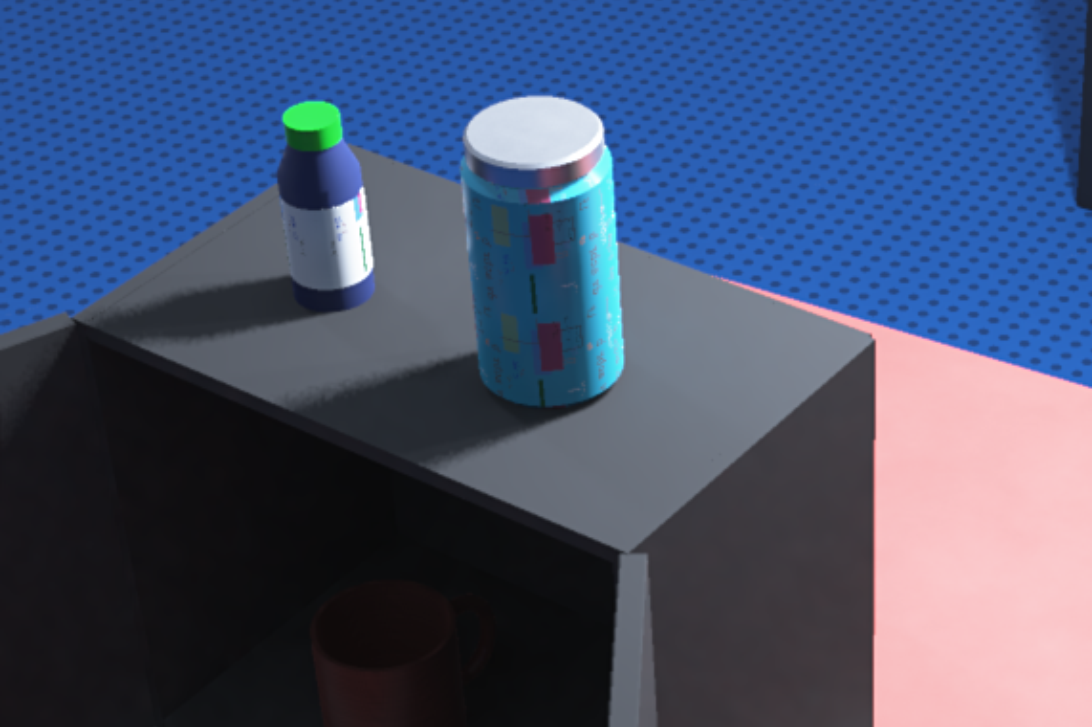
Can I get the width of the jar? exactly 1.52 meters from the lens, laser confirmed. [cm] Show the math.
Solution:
Depth: about 152.0 cm (your figure)
Endpoints: (469, 257), (615, 248)
Size in pixels = sqrt((615 - 469)^2 + (257 - 248)^2) = 146 px
Focal length: about 2960 px
True size = depth * size in pixels / focal length = 152.0 * 146 / 2960 = 7.5 cm
